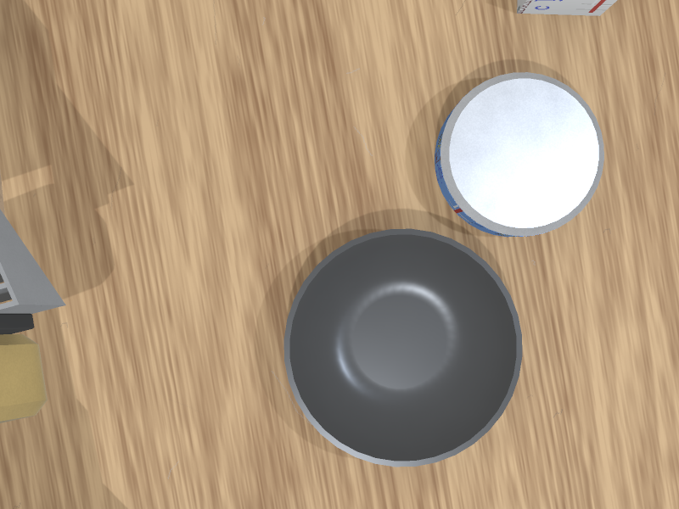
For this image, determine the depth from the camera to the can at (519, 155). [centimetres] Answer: 42.4
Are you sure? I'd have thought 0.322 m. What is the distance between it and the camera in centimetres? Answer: 42.4
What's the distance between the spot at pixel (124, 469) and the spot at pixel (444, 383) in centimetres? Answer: 18.4
